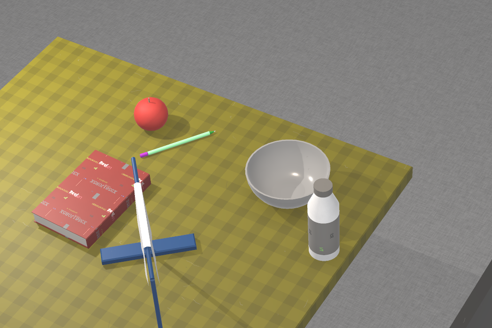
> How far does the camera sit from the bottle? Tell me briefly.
2.01 m.
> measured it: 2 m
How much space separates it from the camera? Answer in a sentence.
That's given as 2 m.
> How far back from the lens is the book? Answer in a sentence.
That's 2.17 m.
